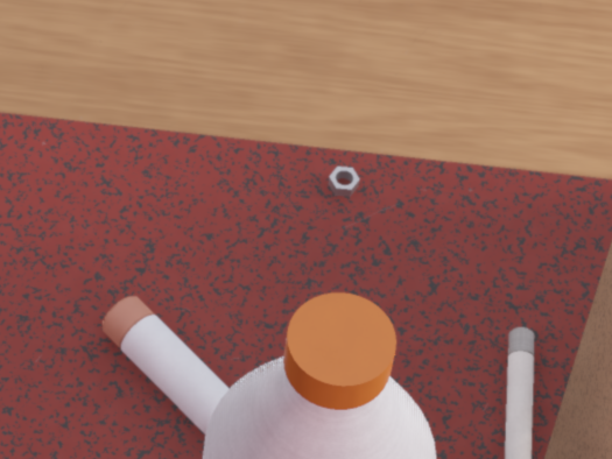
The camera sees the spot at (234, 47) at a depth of 2248 mm.
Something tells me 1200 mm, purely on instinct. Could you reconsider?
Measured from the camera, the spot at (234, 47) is 2248 mm away.
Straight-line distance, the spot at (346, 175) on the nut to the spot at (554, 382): 111 mm.
